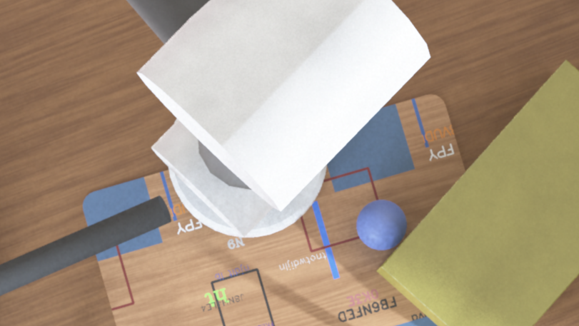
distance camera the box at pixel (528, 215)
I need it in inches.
About 67.2 inches
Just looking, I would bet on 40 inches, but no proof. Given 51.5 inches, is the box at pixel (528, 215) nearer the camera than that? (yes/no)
No
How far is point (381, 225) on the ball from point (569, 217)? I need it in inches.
About 5.8 inches
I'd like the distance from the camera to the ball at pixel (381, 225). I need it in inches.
About 68.4 inches
